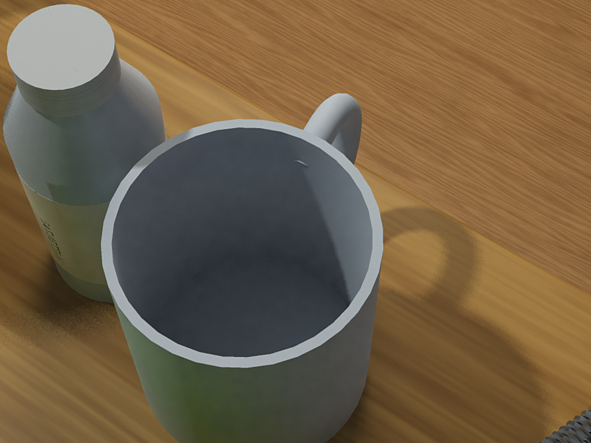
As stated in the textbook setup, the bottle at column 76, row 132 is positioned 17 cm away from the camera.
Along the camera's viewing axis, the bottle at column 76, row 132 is 17 cm out.
